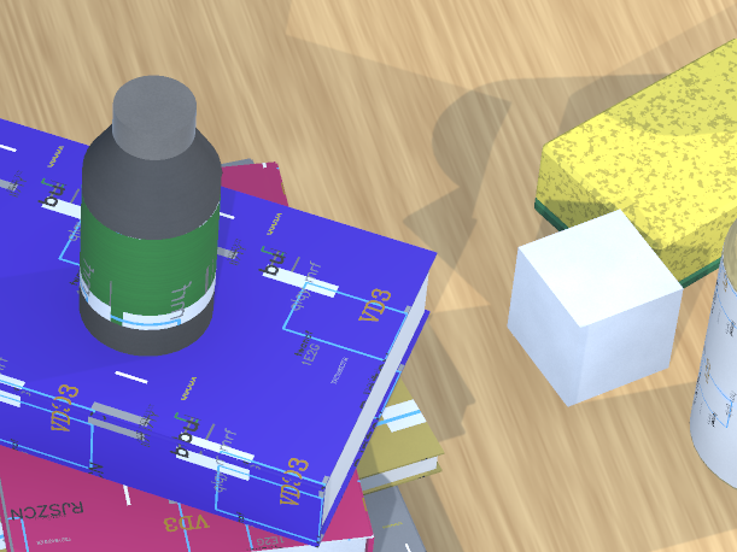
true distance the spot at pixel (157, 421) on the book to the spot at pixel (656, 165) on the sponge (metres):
0.3
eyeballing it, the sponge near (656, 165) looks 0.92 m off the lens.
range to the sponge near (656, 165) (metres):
1.74
